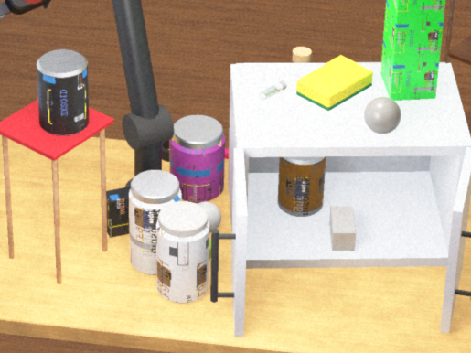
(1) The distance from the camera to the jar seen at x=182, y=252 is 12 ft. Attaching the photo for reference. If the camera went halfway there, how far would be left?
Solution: 6 ft
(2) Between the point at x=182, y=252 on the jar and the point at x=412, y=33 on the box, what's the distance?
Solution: 2.1 ft
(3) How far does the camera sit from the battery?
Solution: 12.5 ft
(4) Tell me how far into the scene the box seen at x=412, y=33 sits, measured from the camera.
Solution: 12.3 ft
